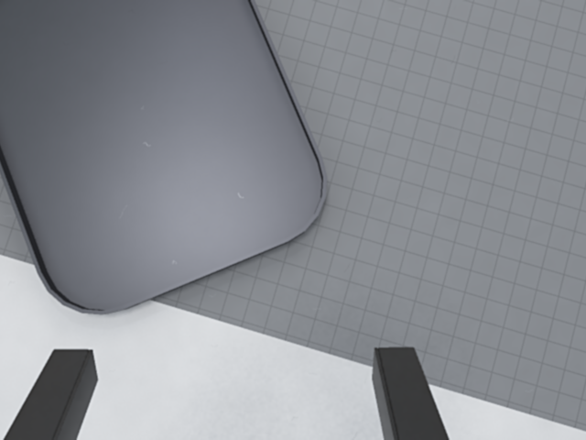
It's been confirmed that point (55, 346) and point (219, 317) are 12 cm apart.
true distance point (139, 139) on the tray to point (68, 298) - 12.6 cm.
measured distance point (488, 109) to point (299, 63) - 14.6 cm.
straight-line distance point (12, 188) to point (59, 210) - 3.6 cm.
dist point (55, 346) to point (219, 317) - 12 cm.
